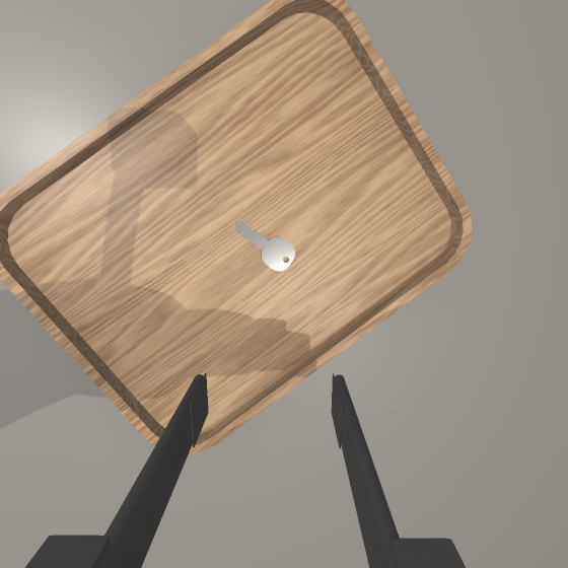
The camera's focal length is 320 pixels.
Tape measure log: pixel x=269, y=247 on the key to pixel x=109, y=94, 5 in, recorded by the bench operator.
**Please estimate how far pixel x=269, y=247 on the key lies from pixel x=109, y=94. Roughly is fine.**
5 in

